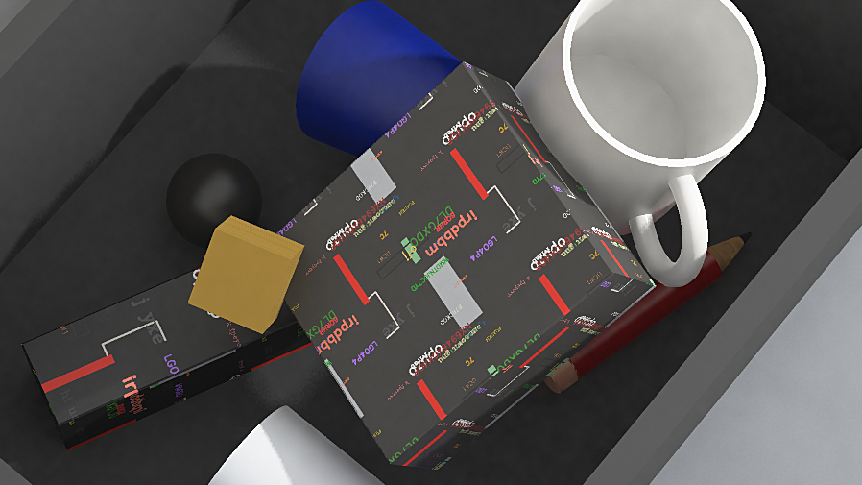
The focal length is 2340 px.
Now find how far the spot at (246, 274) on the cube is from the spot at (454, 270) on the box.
Measured in 3D, the distance from the spot at (454, 270) on the box to the spot at (246, 274) on the cube is 8.3 centimetres.
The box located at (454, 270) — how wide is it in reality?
In reality, the box located at (454, 270) is 12.4 centimetres wide.
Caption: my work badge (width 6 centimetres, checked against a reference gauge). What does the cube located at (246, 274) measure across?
The true width of the cube located at (246, 274) is 3.5 centimetres.
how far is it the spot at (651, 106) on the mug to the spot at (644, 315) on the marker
Going straight from the spot at (651, 106) on the mug to the spot at (644, 315) on the marker covers 9.7 centimetres.
